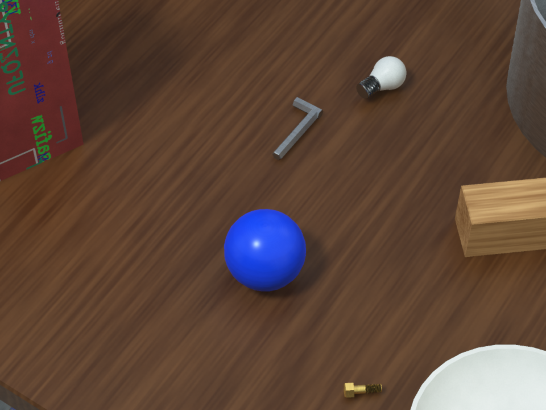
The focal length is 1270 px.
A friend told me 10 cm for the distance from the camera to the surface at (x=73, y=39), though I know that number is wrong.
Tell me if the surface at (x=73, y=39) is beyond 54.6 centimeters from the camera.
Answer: yes
